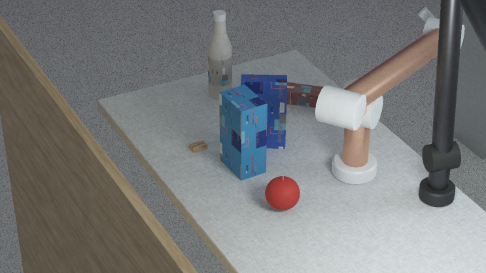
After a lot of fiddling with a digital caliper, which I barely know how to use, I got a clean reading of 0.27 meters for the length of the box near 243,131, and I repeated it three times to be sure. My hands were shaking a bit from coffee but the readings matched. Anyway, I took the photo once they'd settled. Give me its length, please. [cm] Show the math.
True span ≈ 27.0 cm (as stated)
So the length is 27.0 cm.
